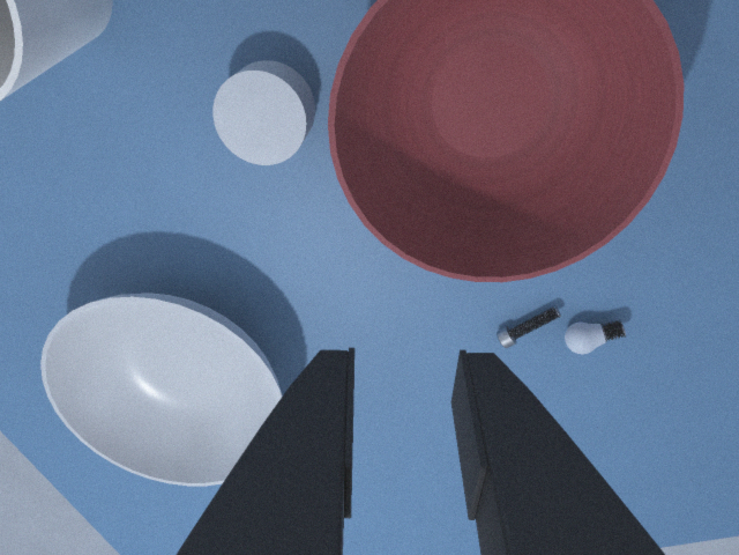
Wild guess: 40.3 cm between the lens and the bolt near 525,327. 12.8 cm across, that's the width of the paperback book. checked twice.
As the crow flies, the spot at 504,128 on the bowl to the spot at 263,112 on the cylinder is 12.4 cm.
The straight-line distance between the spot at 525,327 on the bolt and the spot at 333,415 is 28.2 cm.
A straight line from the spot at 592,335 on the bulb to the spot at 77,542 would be 223.6 cm long.
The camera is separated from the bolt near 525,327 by 36.3 cm.
